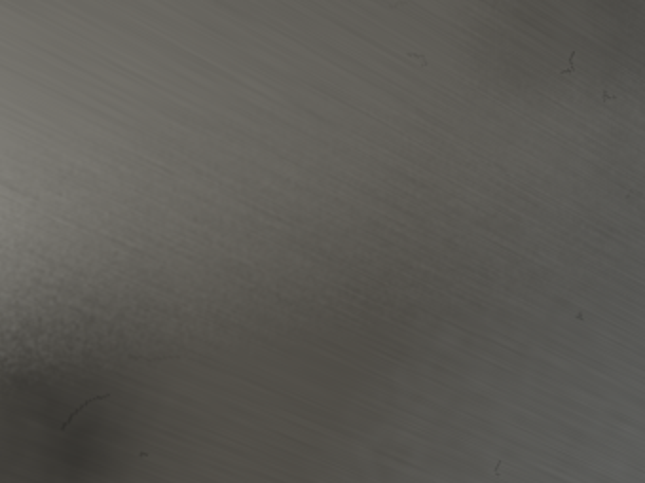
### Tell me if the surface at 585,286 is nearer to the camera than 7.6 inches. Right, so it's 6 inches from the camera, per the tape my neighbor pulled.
Yes

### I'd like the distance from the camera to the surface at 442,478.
Around 5.5 inches

